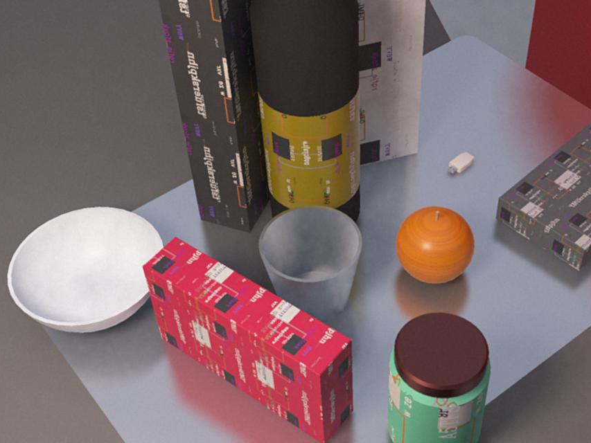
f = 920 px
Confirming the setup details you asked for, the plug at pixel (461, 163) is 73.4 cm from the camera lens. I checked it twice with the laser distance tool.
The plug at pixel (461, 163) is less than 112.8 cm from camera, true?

Yes.

